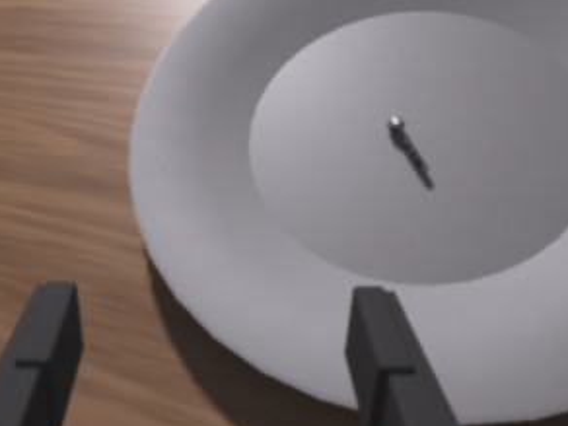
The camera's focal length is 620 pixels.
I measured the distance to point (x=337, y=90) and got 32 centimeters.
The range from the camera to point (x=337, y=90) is 32 centimeters.
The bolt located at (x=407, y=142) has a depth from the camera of 29.3 centimeters.
